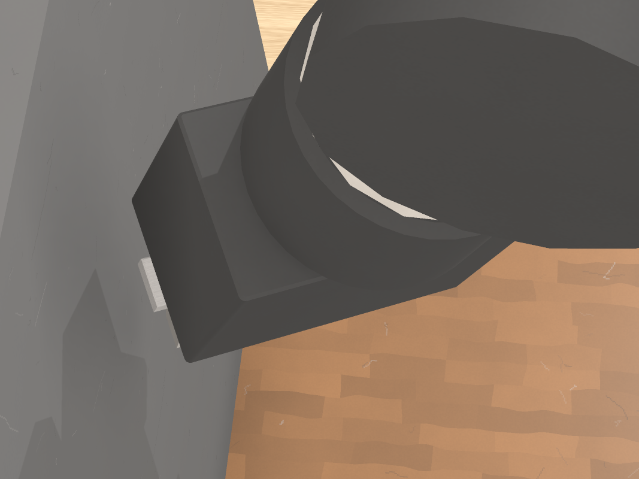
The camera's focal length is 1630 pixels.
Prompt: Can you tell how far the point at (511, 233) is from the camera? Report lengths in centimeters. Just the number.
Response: 32.3

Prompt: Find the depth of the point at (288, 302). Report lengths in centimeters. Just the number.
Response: 41.2

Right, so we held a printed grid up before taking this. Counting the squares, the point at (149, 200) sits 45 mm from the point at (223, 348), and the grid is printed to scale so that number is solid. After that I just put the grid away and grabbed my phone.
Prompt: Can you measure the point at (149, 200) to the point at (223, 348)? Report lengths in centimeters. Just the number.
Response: 4.5

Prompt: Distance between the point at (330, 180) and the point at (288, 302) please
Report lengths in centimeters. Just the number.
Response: 6.1

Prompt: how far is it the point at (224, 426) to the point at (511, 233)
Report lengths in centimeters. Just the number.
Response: 39.7

